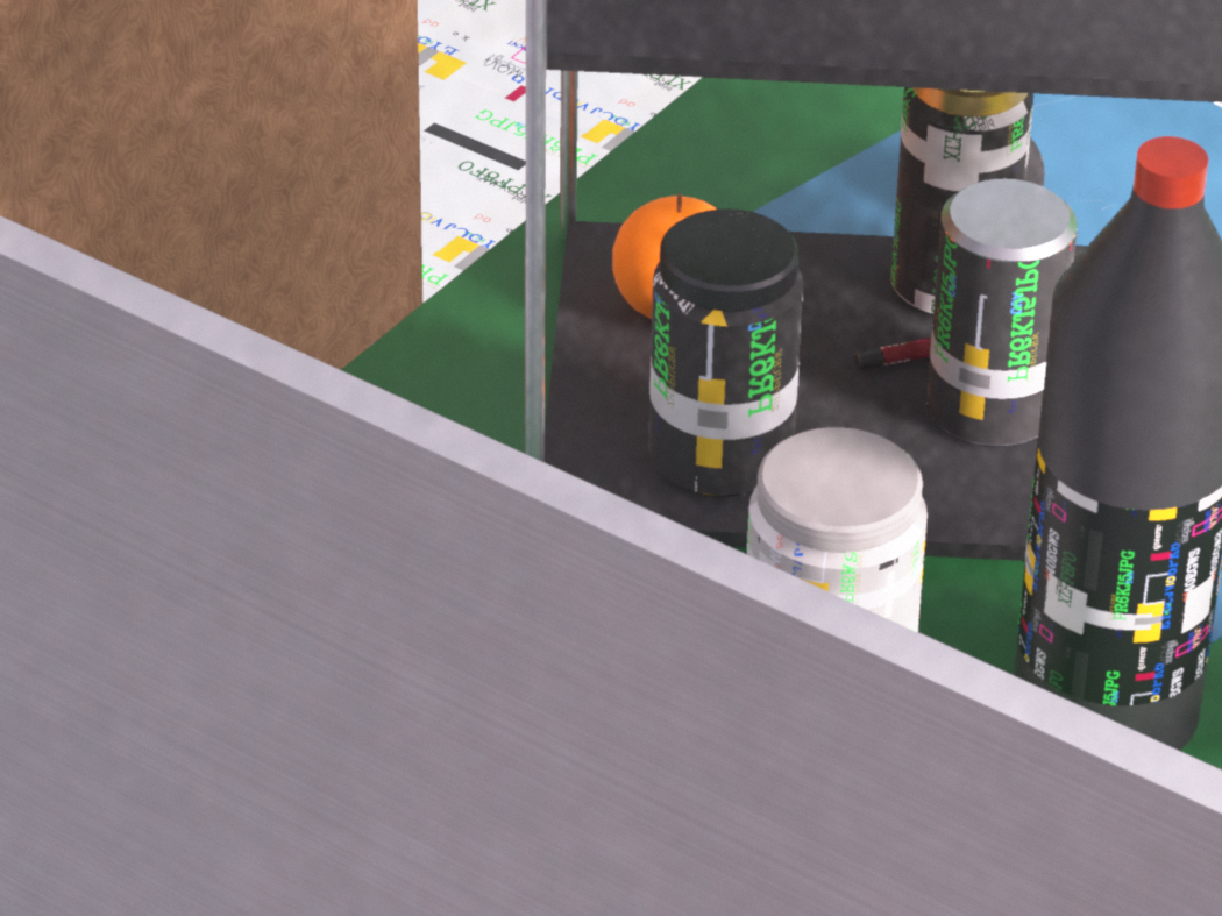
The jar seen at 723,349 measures 0.07 m across.
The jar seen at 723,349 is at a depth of 1.94 m.
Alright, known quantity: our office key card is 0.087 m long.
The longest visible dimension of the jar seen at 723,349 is 0.14 m.
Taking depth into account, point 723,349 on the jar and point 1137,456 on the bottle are 0.26 m apart.
